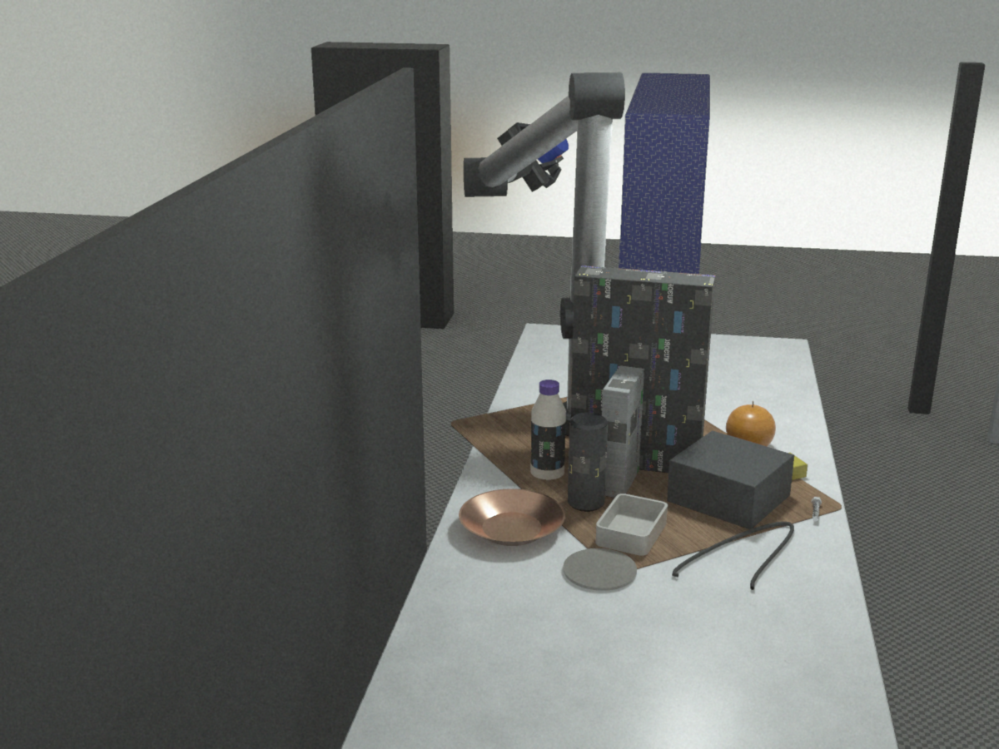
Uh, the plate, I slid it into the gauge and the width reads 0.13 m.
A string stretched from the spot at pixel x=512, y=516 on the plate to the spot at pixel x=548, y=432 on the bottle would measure 0.13 m.
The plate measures 0.13 m across.
